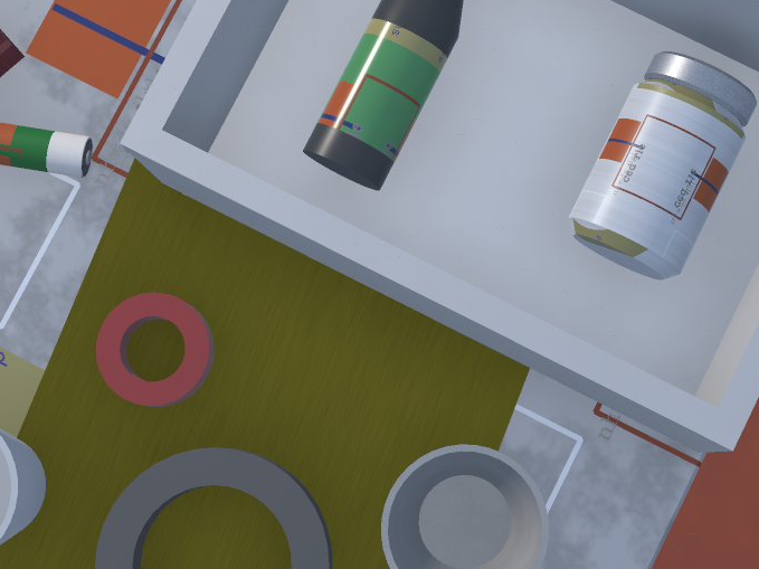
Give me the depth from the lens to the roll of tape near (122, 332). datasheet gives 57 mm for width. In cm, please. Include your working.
Actual size ≈ 5.7 cm (from the question)
Edges: (96, 349), (212, 349)
Apparent size = 212 - 96 = 116 px
Focal length ≈ 1870 px
Depth = focal length * actual size / apparent size = 1870 * 5.7 / 116 = 91.9 cm
